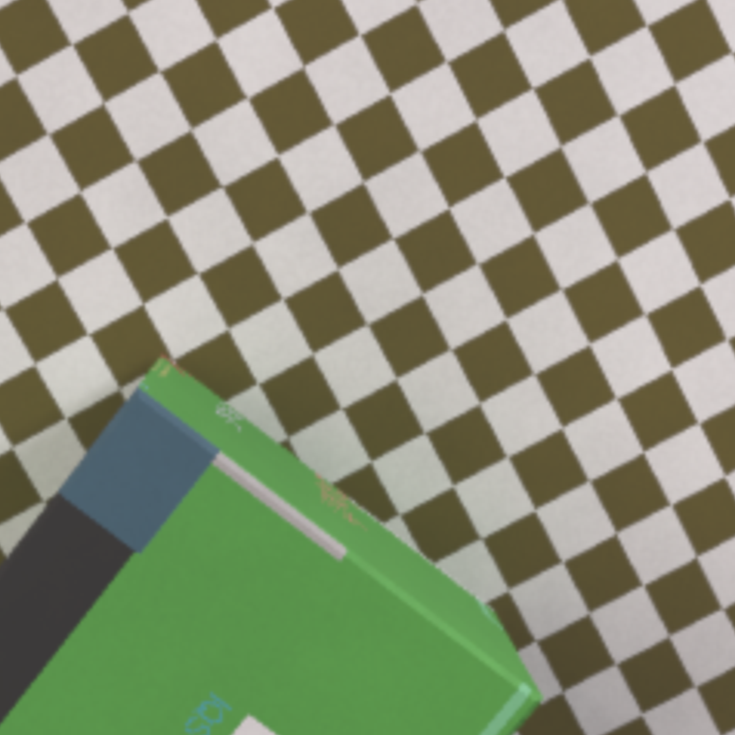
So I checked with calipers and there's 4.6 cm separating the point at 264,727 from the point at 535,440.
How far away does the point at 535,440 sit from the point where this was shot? 15.9 cm from the camera.
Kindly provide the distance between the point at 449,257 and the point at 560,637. 4 cm
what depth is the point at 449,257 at 15.7 cm.
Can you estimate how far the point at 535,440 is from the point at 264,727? No need to estimate: it's 4.6 cm.
